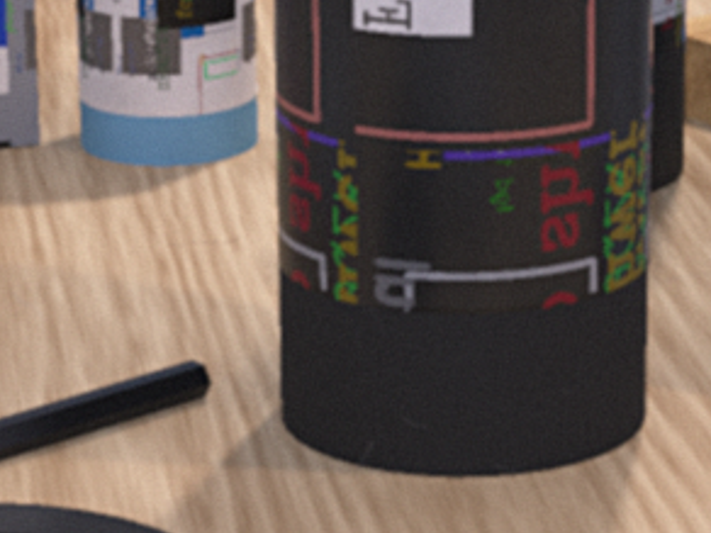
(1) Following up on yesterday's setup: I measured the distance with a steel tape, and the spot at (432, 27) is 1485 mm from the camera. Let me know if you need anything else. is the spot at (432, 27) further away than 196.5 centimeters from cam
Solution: No
